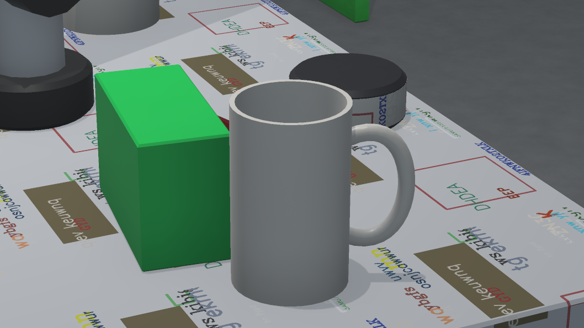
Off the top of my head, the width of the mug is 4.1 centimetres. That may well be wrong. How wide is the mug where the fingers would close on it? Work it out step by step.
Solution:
Distance ≈ 86.3 cm
Edges: (230, 193), (414, 191)
Apparent span = √((414 - 230)² + (193 - 191)²) = 184 px
Focal length ≈ 1540 px
Actual span = distance × apparent span / focal length = 86.3 × 184 / 1540 = 10.3 cm
